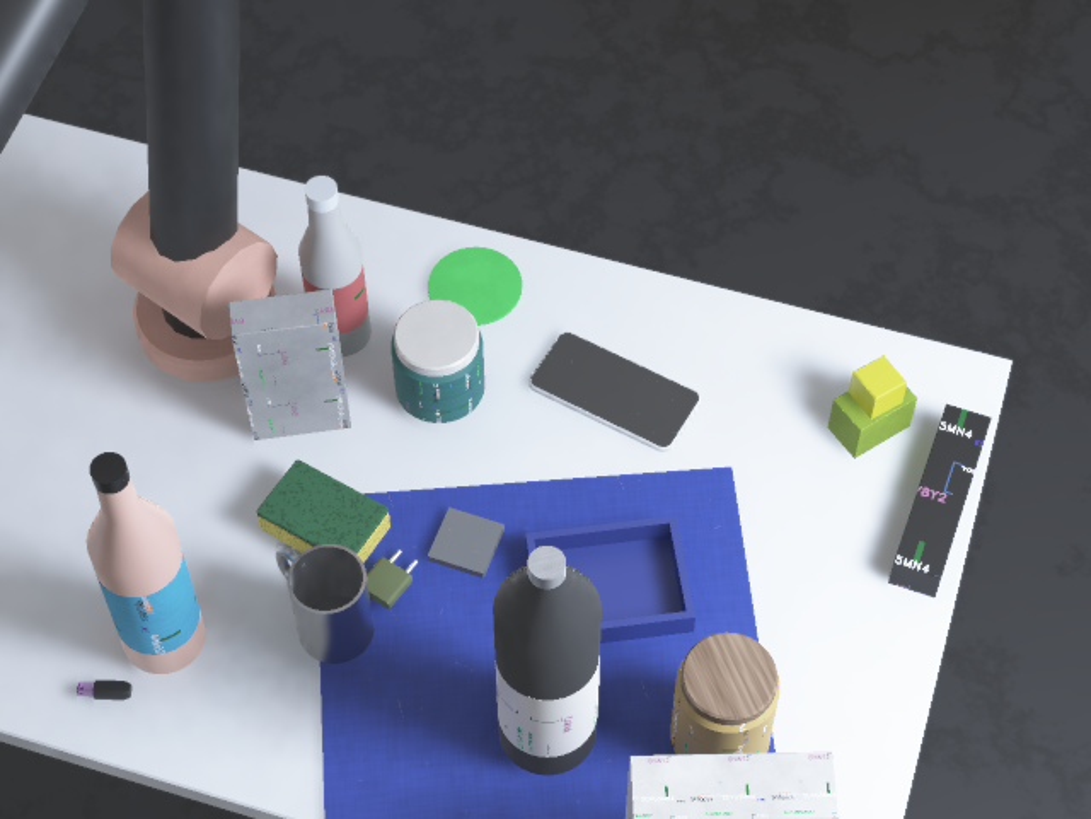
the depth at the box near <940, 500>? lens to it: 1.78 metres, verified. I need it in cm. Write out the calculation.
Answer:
Depth = 178.0 cm (your figure)
There's nothing to calculate: the depth is 178.0 cm.
